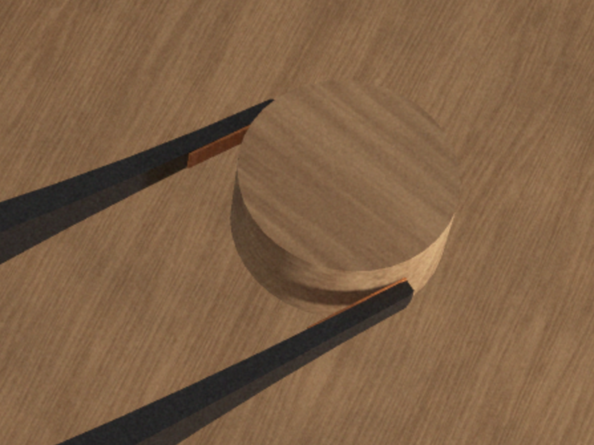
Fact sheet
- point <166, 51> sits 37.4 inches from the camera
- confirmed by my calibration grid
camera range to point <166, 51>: 37.4 inches
